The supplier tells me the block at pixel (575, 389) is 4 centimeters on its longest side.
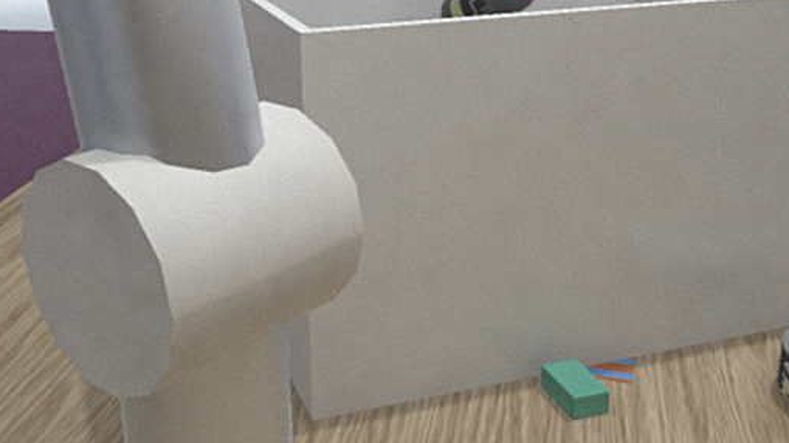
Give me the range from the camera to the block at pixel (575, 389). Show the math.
Physical size ≈ 4.0 cm (your figure)
Edge pixels: (550, 364), (600, 414)
Size in pixels = √((600 − 550)² + (414 − 364)²) = 71 px
Focal length ≈ 1010 px
Distance = focal length × physical size / size in pixels = 1010 × 4.0 / 71 = 56.9 cm
